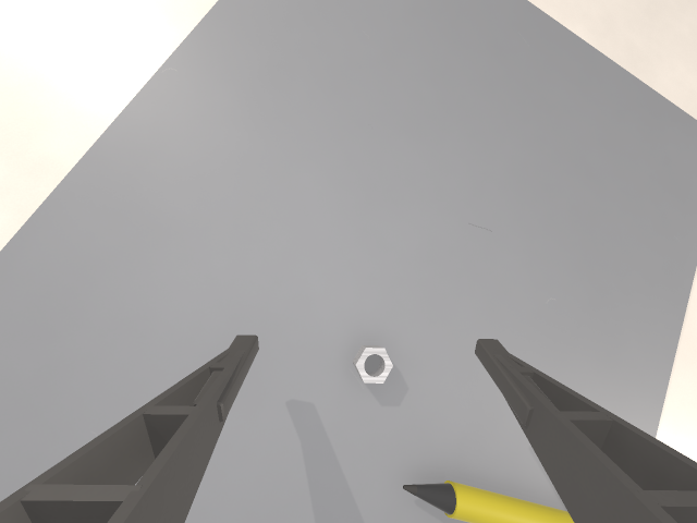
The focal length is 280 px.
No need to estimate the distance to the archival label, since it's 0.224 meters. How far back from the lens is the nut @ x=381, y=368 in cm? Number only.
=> 13.6
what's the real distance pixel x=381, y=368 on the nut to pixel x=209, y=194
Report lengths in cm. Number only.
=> 12.1
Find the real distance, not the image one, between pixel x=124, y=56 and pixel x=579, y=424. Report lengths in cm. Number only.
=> 24
